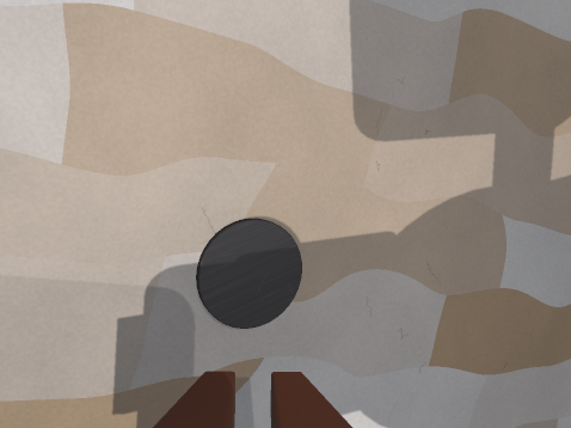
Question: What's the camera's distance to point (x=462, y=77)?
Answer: 13.1 centimetres

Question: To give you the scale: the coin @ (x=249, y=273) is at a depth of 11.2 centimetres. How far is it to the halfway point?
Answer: 5.6 centimetres

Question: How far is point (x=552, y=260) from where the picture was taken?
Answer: 15.8 centimetres

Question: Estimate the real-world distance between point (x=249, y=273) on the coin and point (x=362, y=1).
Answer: 6.5 centimetres

